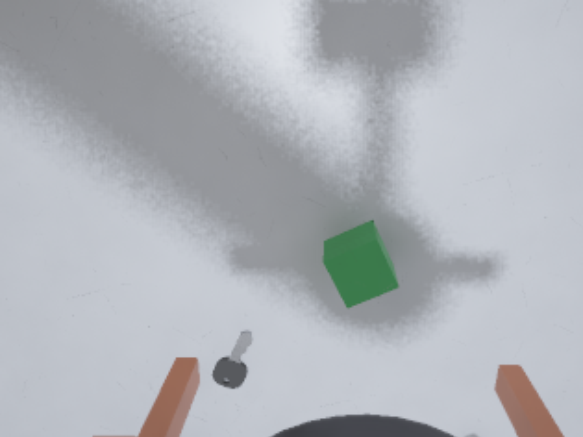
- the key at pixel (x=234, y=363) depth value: 316 millimetres
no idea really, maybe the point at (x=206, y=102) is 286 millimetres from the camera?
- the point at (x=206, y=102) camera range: 270 millimetres
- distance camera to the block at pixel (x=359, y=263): 259 millimetres
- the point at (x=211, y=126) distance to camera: 273 millimetres
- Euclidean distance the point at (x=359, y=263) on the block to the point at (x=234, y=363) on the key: 112 millimetres
